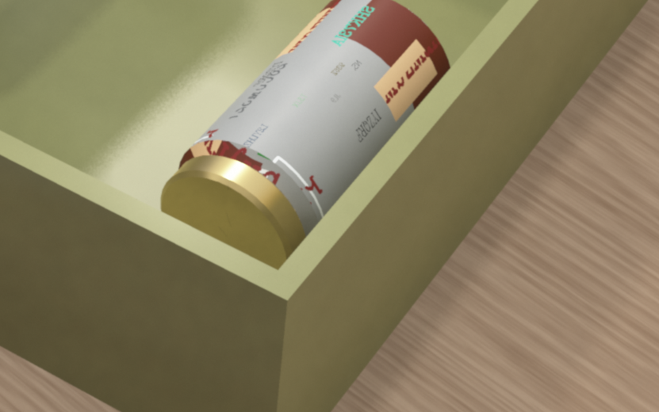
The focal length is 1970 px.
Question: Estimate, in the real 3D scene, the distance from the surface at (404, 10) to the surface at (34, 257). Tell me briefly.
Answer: From the surface at (404, 10) to the surface at (34, 257) it is 219mm.

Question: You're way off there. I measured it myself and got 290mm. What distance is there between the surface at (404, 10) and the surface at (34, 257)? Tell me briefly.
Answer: The direct distance between the surface at (404, 10) and the surface at (34, 257) works out to 290mm.

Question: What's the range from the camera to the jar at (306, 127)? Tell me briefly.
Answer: The camera sees the jar at (306, 127) at a depth of 1116mm.

